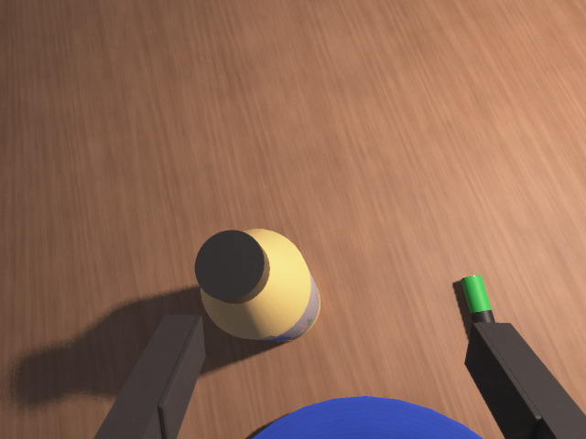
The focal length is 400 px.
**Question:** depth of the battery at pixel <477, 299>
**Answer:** 282 millimetres

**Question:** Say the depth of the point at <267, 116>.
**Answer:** 366 millimetres

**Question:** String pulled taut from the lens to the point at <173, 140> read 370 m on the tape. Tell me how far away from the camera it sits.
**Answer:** About 371 millimetres, going by the photo. Is 370 m a typo?

